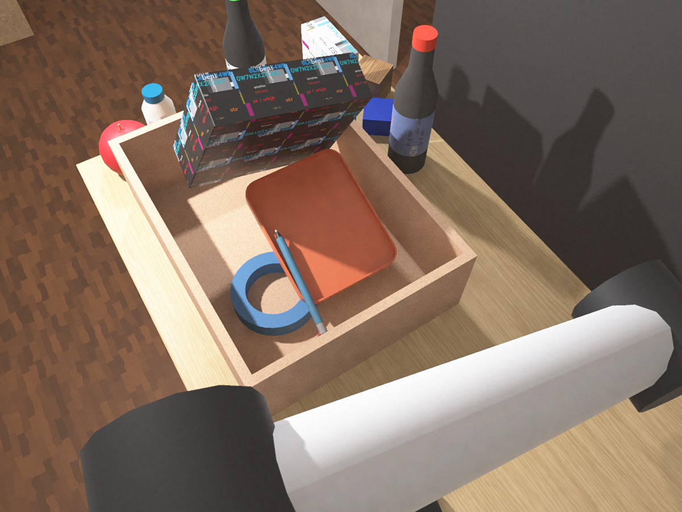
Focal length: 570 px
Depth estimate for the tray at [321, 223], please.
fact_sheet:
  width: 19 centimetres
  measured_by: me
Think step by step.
Real size ≈ 19.0 cm, as given
Opposite edges: (272, 250), (366, 198)
Size in the image = sqrt((366 - 272)^2 + (250 - 198)^2) = 107 px
Distance = focal length * real size / size in the image = 570 * 19.0 / 107 = 101.2 cm
